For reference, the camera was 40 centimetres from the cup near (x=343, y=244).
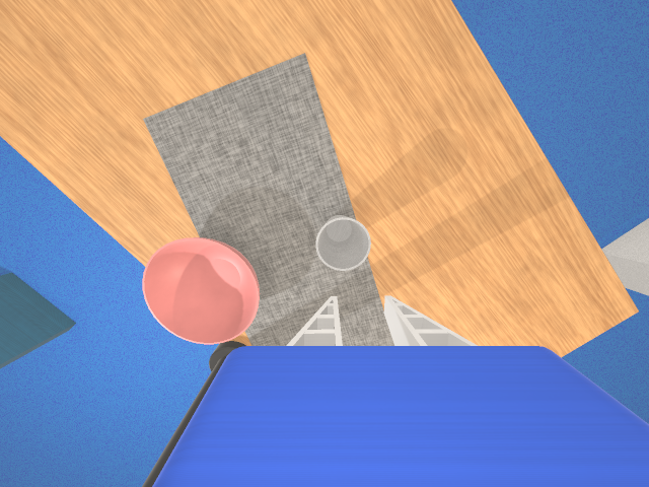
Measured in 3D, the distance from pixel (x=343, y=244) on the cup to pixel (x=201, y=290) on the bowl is 29 centimetres.
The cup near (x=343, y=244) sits 40 centimetres from the camera.
